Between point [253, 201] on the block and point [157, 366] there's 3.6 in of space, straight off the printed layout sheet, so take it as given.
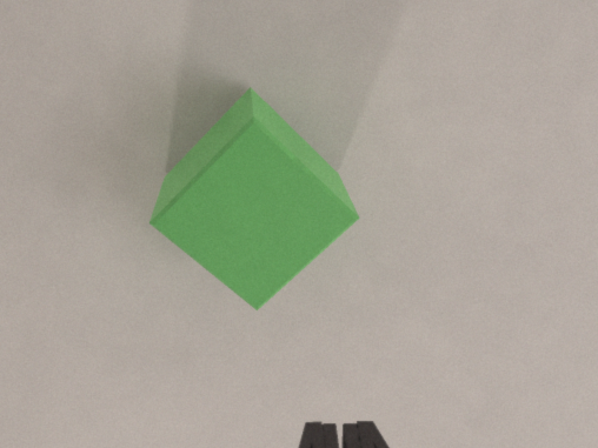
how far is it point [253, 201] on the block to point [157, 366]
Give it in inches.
3.6

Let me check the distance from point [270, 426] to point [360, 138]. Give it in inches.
4.5

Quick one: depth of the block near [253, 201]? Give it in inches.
5.8

